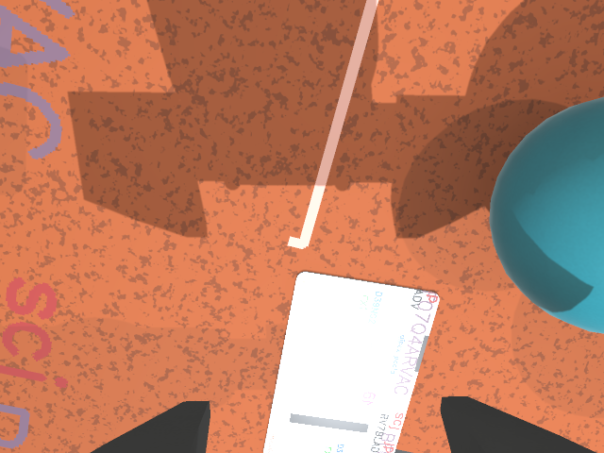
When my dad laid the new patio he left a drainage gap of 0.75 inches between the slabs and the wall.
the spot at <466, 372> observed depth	7.6 inches.
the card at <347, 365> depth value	7.4 inches.
